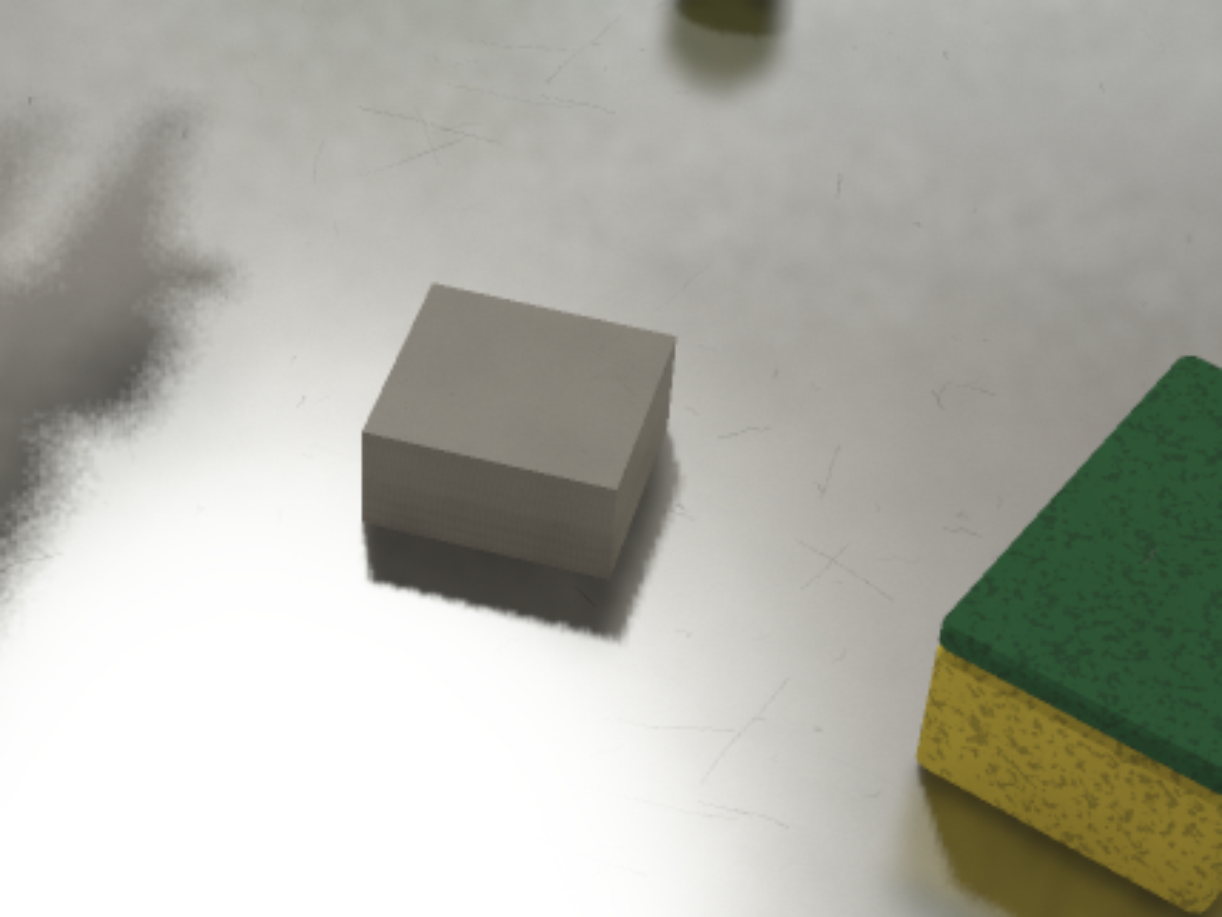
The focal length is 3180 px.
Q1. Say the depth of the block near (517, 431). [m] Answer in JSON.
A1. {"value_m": 0.6}

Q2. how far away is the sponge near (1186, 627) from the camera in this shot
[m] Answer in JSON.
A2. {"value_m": 0.552}

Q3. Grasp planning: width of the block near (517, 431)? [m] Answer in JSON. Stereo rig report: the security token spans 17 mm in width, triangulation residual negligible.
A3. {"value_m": 0.054}

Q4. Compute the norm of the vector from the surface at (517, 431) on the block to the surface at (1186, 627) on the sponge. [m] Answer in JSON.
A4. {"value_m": 0.131}

